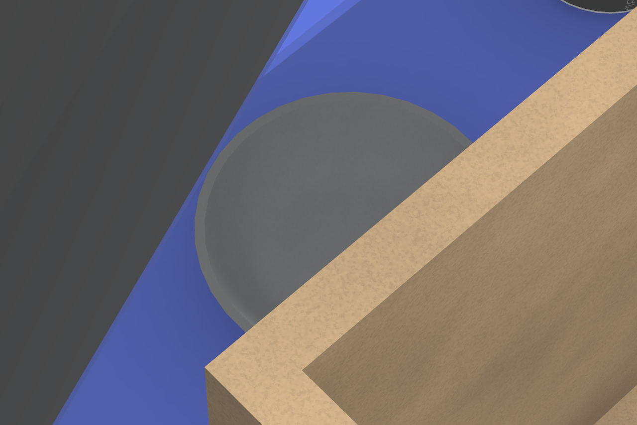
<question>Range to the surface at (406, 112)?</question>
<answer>25.7 in or so.</answer>
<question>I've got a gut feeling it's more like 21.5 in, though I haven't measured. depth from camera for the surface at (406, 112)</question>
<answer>The depth is 25.7 in.</answer>
